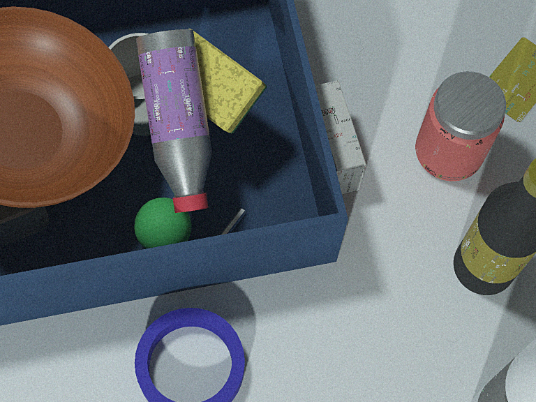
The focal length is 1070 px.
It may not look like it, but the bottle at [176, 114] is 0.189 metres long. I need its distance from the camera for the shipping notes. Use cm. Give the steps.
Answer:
Physical size = 18.9 cm (your figure)
Endpoints: (164, 31), (191, 210)
Size in the image = √((191 - 164)² + (210 - 31)²) = 181 px
Distance = focal length · physical size / size in the image = 1070 · 18.9 / 181 = 111.7 cm
